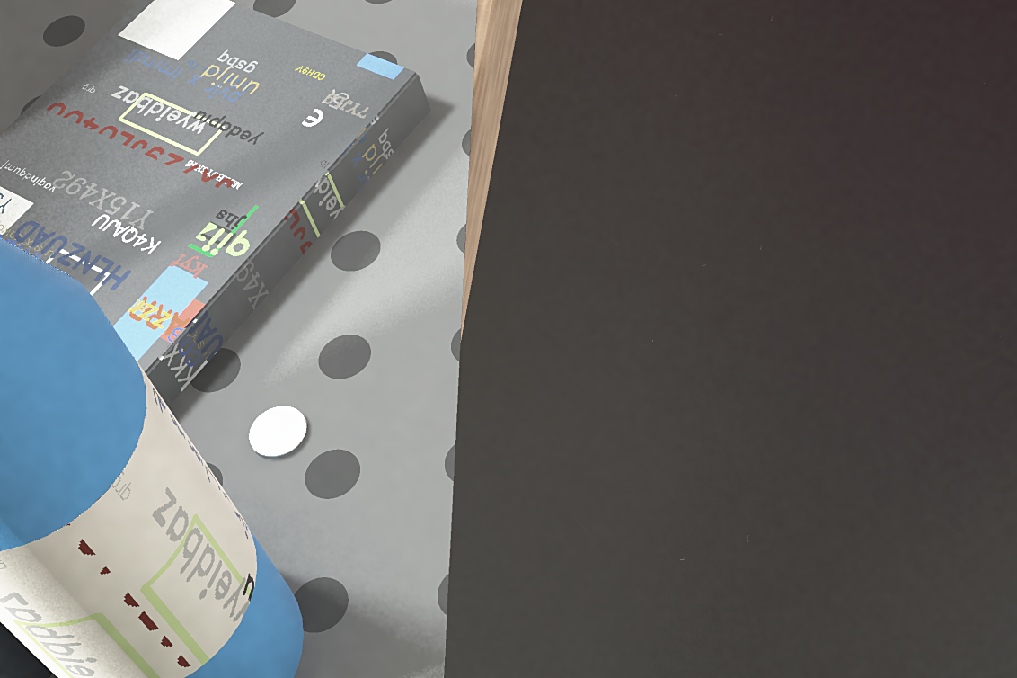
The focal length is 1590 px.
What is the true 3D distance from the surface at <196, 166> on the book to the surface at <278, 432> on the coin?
4.2 inches.
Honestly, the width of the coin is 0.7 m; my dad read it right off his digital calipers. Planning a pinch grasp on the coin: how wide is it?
Roughly 0.7 inches. The 0.7 m figure must have the wrong number or unit.
